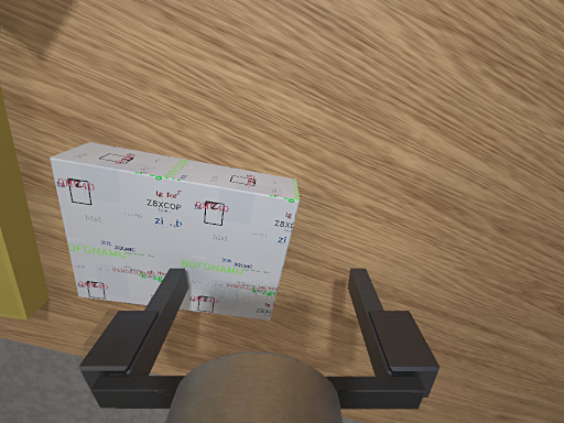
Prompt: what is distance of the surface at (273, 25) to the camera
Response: Roughly 140 millimetres

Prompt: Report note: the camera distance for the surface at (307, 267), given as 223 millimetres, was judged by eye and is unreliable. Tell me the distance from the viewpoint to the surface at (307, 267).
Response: Roughly 215 millimetres

